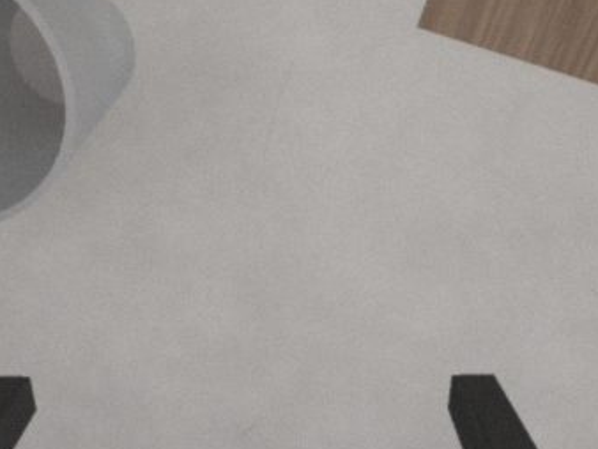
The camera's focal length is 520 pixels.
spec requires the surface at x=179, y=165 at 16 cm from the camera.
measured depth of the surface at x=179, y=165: 26.4 cm
